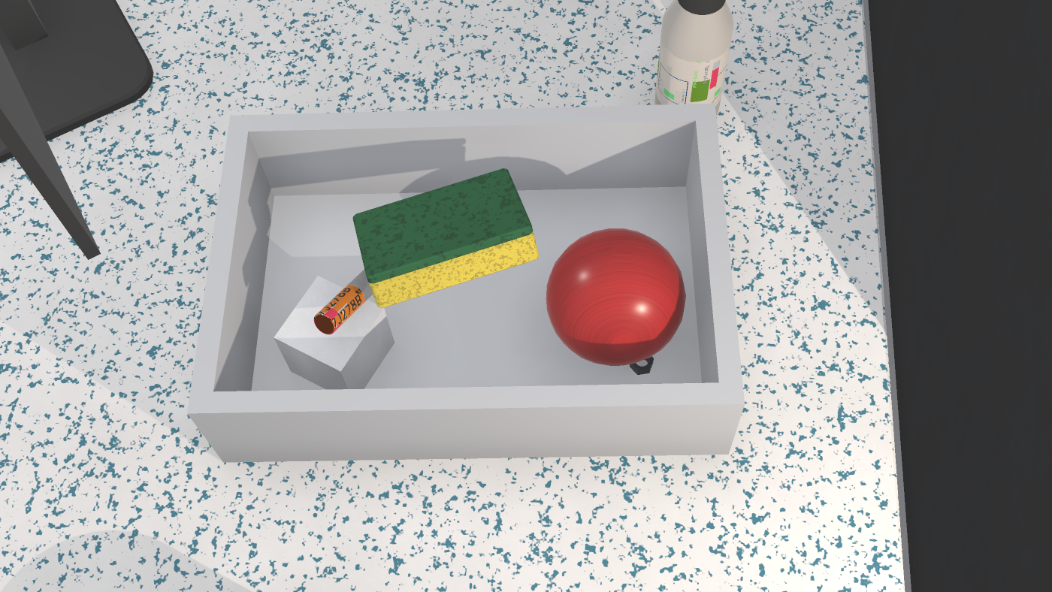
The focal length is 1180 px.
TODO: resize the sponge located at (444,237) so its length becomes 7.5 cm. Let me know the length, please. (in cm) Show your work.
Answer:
Distance from the camera ≈ 66.8 cm
Endpoints: (363, 262), (525, 212)
Size in pixels = √((525 − 363)² + (262 − 212)²) = 170 px
Real size = distance from the camera × size in pixels / focal length = 66.8 × 170 / 1180 = 9.6 cm
